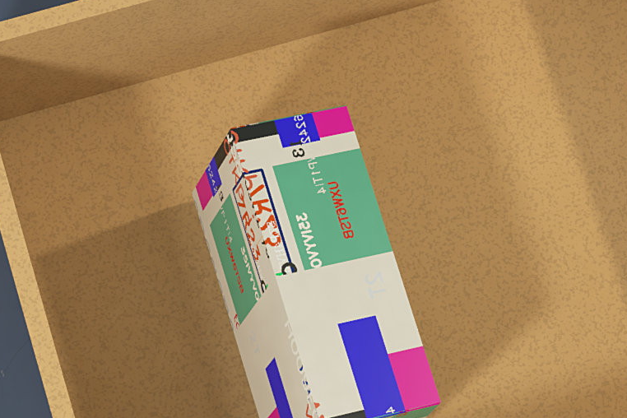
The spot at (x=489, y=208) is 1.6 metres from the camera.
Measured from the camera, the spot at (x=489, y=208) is 1.6 metres away.
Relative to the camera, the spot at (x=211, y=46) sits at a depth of 1.59 metres.
